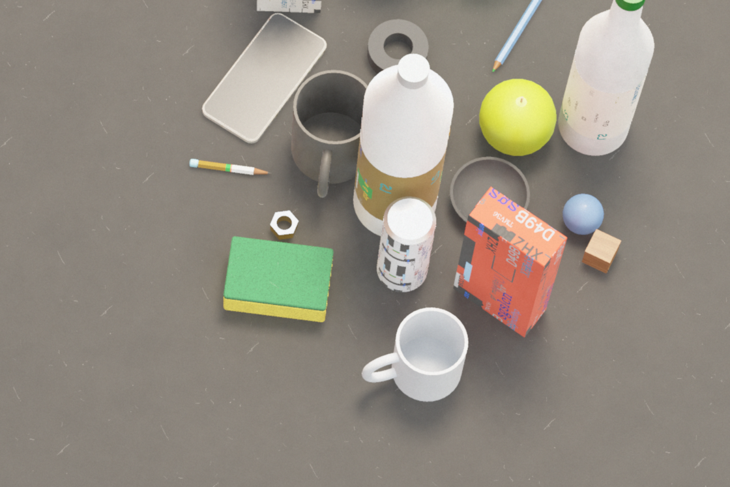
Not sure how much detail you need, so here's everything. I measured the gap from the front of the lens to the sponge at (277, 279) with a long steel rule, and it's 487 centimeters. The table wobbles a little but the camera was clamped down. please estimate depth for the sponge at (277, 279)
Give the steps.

Depth = 487.0 cm (as stated)
Answer: 487.0 cm
